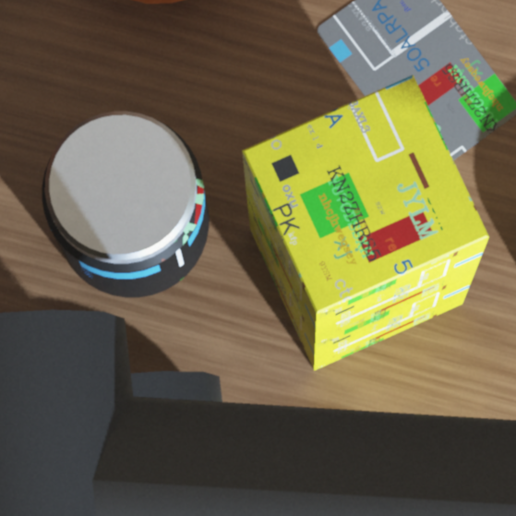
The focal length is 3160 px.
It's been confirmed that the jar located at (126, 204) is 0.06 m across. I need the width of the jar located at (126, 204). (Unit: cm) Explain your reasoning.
Actual span = 6.0 cm (from the question)
So the width is 6.0 cm.
